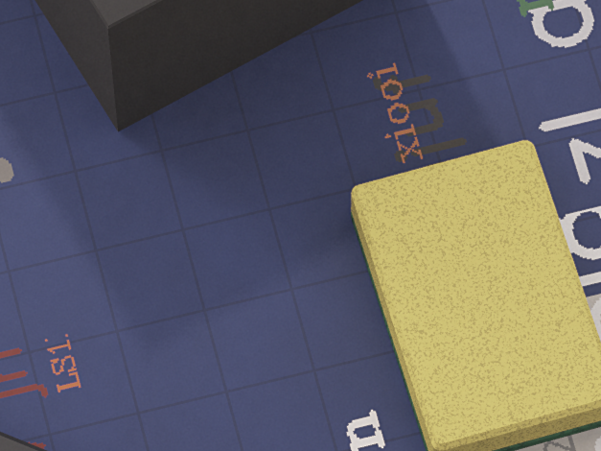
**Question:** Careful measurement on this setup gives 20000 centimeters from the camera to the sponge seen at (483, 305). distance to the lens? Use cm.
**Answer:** Roughly 162 centimeters. The 20000 centimeters figure must have the wrong number or unit.

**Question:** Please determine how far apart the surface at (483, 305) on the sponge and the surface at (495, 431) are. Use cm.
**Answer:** 5 centimeters

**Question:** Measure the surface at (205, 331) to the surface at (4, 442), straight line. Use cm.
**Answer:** 9 centimeters

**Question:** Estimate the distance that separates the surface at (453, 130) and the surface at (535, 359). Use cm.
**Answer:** 11 centimeters

